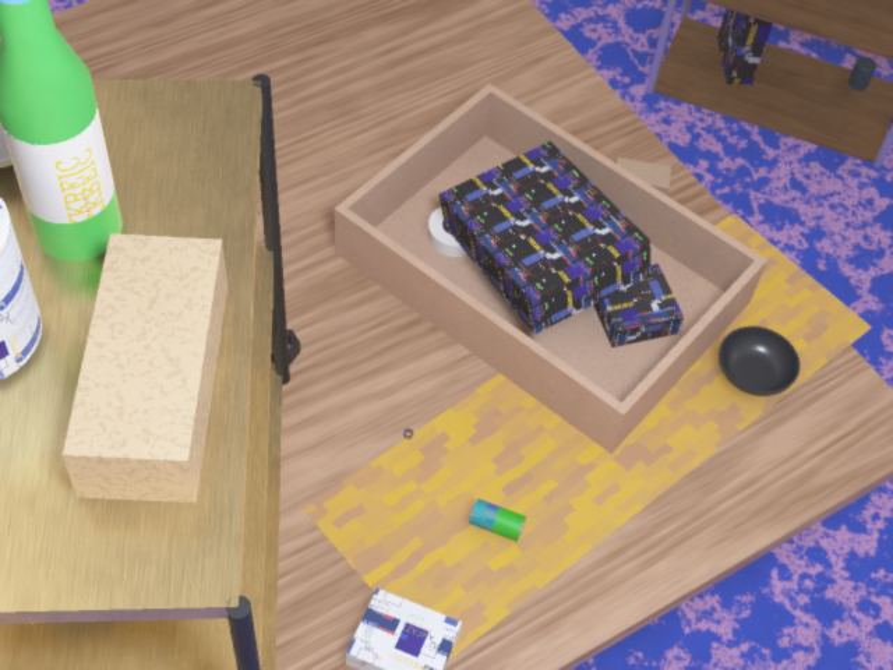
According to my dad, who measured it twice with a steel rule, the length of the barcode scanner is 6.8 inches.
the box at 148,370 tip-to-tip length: 6.8 inches
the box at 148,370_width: 3.2 inches
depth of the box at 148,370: 31.7 inches
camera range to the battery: 49.7 inches
